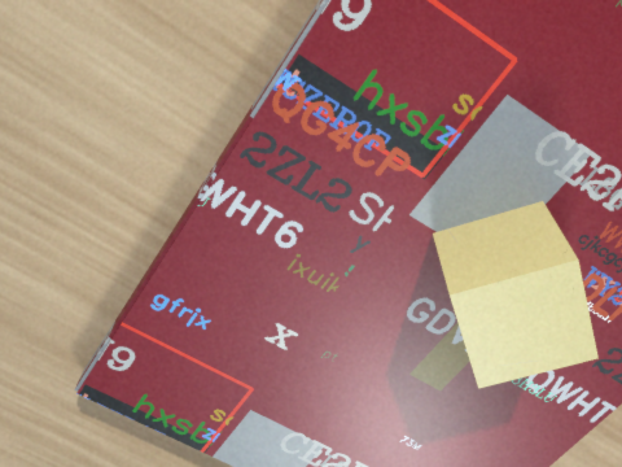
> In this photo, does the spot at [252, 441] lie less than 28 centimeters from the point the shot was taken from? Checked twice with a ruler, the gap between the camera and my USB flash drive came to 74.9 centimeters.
yes
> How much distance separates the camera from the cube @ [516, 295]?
16.5 centimeters
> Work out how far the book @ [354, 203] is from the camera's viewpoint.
18.7 centimeters
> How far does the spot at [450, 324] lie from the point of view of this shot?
20.5 centimeters
